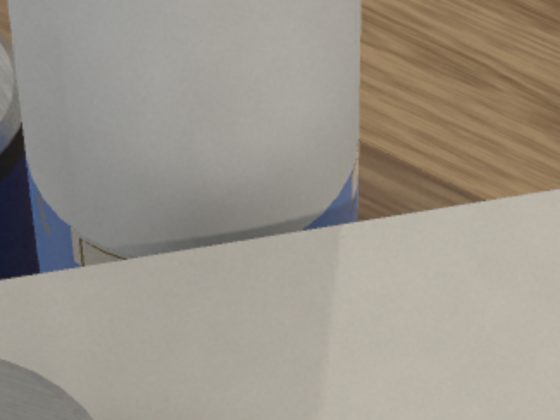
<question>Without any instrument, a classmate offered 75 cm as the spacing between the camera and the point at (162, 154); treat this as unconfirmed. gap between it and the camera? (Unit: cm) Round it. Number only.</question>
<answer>70</answer>
